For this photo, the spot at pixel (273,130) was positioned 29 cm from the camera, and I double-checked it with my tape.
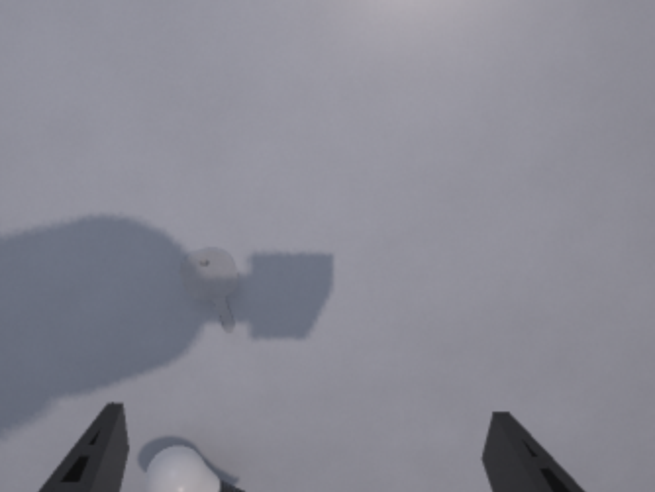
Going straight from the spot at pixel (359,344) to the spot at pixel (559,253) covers 12 cm.
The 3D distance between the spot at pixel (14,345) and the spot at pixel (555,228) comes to 32 cm.
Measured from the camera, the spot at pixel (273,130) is 29 cm away.
